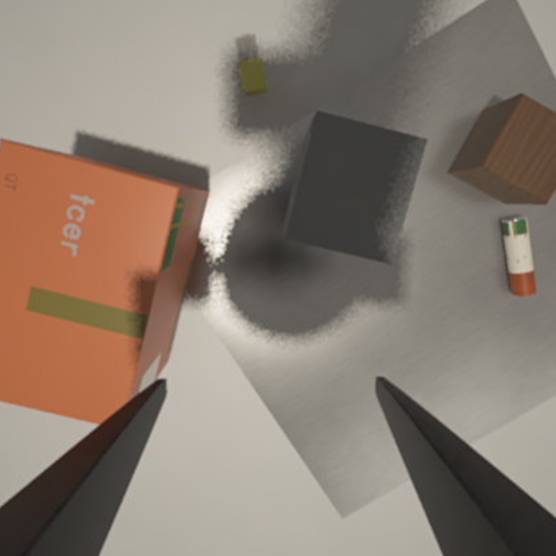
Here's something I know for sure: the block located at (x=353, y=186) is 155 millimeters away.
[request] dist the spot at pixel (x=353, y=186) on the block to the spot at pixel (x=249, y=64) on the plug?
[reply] About 91 millimeters
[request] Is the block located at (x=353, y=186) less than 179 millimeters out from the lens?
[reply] Yes
